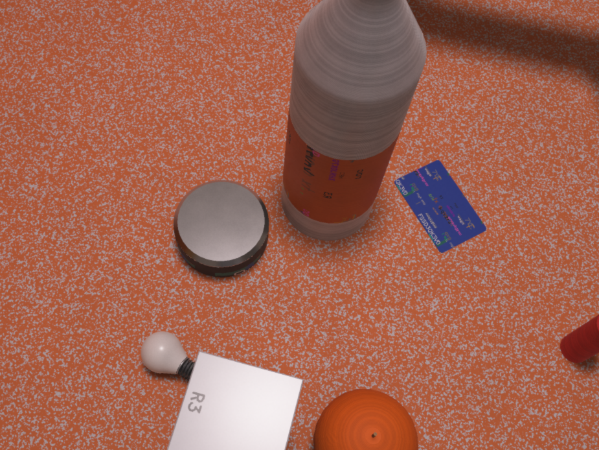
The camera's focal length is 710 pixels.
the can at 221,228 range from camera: 630 millimeters
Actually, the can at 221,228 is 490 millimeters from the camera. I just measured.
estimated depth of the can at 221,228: 490 millimeters
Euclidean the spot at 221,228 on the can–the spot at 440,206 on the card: 167 millimeters
